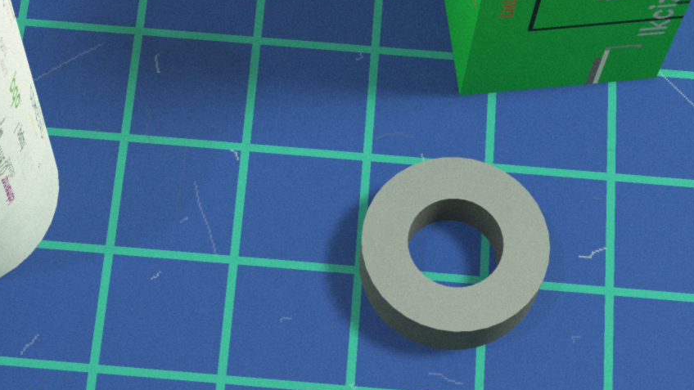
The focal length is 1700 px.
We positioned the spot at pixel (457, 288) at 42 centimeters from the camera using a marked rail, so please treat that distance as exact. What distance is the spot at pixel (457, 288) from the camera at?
42 centimeters
